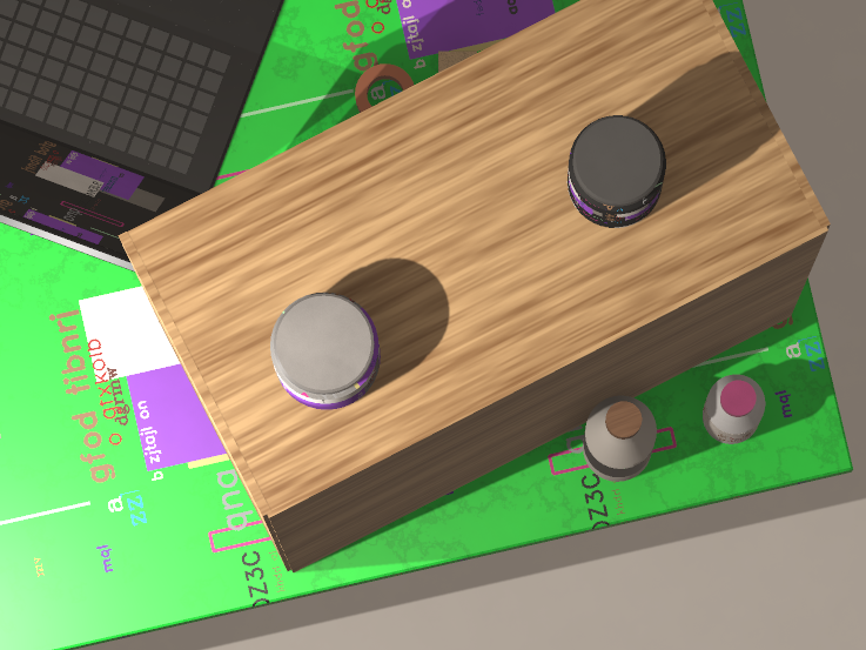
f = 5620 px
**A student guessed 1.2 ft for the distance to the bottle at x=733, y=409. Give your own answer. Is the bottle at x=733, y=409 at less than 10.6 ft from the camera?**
nope

